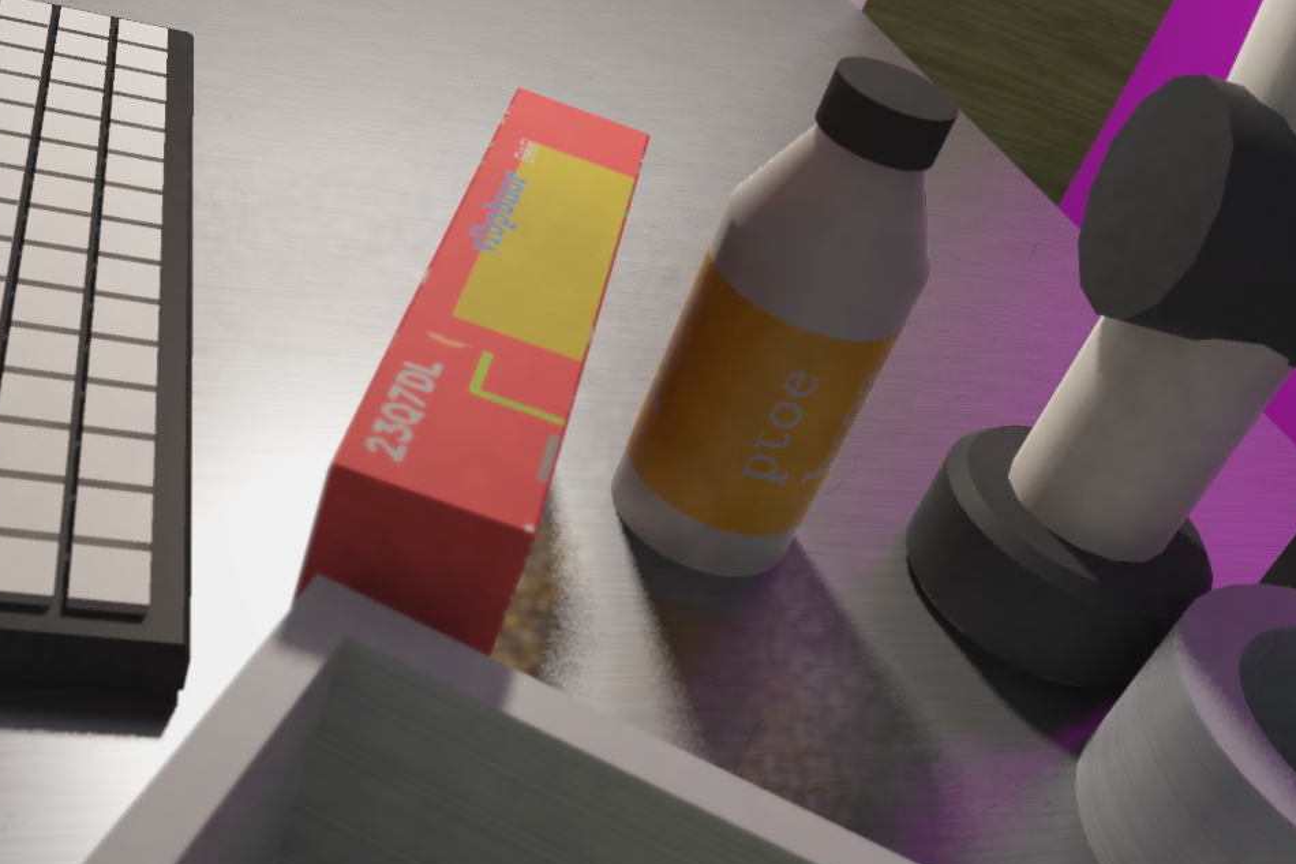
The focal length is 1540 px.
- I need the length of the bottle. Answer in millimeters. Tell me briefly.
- Approximately 135 mm.
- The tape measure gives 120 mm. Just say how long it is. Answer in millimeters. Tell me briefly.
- 120 mm end to end.
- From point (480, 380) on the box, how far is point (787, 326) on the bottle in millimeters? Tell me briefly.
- It comes to 99 mm.
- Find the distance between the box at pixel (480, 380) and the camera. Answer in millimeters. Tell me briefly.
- The depth is 248 mm.
